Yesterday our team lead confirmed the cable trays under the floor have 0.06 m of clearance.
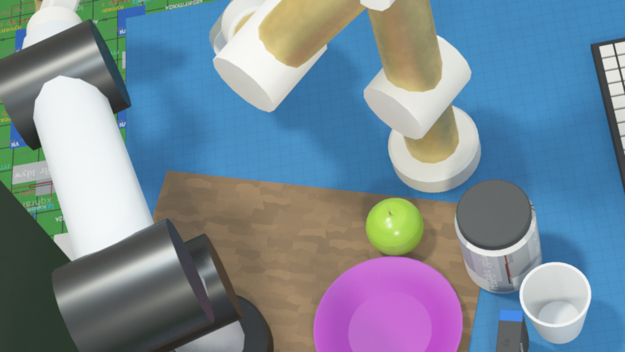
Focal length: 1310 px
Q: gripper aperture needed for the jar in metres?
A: 0.09 m
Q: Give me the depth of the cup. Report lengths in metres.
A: 1.49 m
